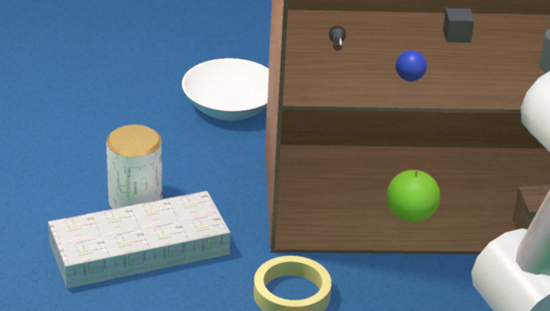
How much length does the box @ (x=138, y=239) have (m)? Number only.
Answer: 0.23
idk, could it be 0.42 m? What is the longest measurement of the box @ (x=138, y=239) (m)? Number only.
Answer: 0.23
